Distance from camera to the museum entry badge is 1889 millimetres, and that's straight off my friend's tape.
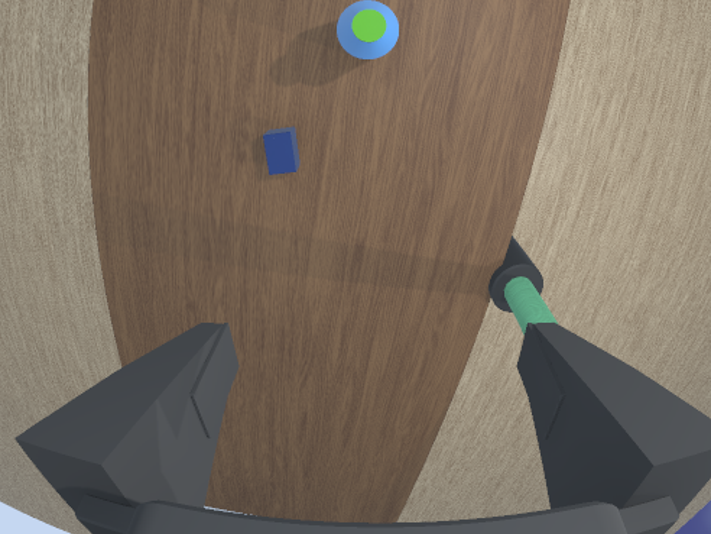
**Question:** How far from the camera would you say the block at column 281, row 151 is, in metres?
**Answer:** 0.506 m.

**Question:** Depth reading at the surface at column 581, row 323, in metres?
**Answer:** 1.684 m.

